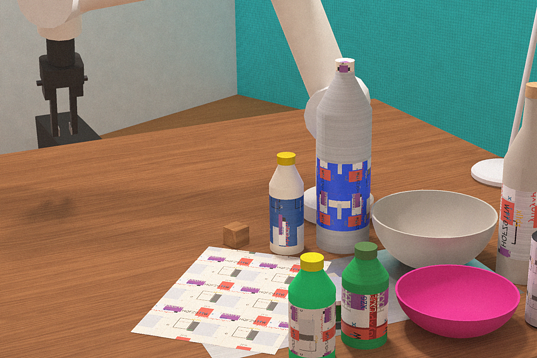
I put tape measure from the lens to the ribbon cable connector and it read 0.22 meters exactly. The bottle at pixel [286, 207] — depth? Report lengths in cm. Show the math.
Actual span: about 16.9 cm
Opposite edges: (285, 151), (287, 255)
Span in the image = sqrt((287 - 285)^2 + (255 - 151)^2) = 104 px
Focal length: about 970 px
Depth = focal length * actual span / span in the image = 970 * 16.9 / 104 = 157.6 cm
